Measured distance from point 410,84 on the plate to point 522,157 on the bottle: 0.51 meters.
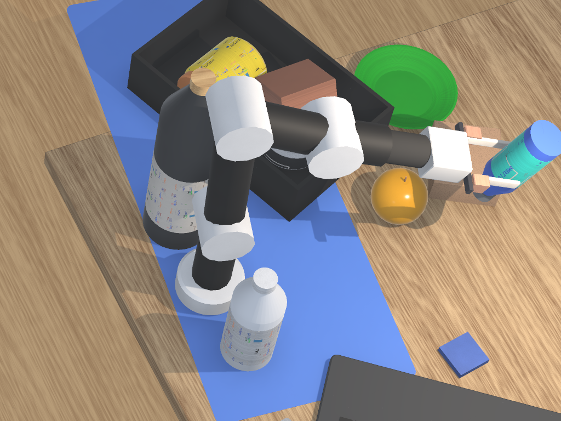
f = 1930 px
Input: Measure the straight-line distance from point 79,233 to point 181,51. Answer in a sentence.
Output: It comes to 0.87 meters.
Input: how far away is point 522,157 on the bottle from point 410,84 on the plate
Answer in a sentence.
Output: It comes to 0.51 meters.
